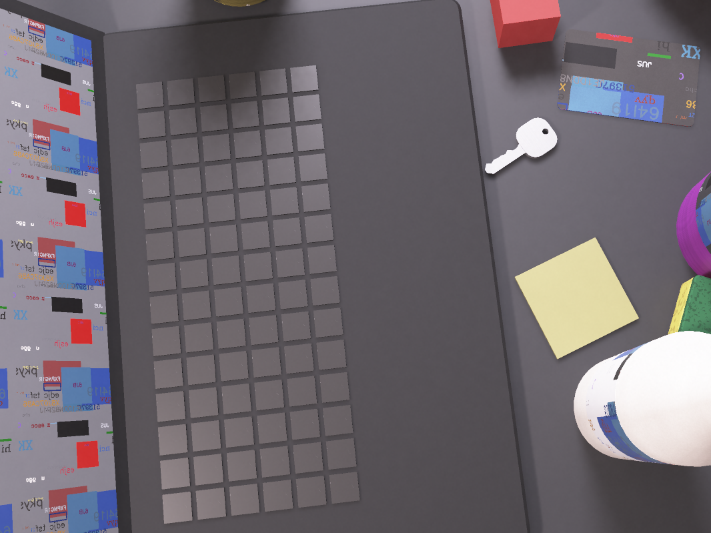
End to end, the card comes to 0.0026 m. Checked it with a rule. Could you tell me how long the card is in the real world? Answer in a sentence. 0.0026 m can't be right. It looks like about 0.086 m.
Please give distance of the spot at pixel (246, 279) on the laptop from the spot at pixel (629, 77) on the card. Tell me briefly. 0.269 m or so.
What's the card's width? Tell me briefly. Close to 0.053 m.
